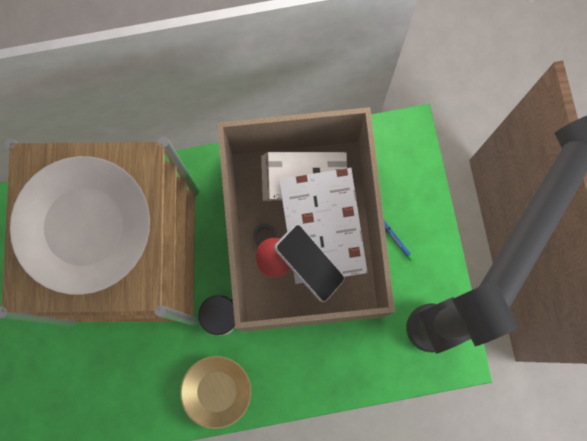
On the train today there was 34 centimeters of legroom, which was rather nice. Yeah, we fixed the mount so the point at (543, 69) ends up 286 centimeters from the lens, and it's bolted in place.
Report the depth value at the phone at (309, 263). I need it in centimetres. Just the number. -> 169
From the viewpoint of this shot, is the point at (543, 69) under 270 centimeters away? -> No
